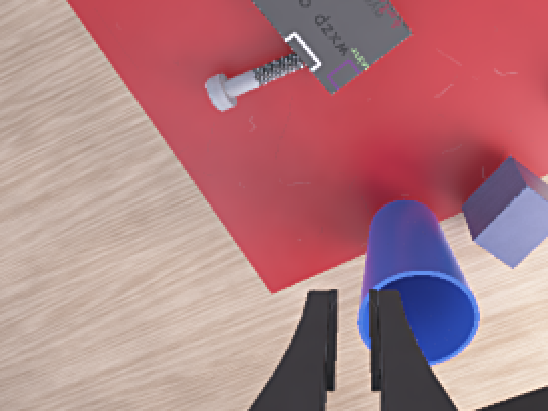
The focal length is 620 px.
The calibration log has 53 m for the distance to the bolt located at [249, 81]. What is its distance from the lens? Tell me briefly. It looks closer to 0.398 m, so I'd double-check that 53 m.
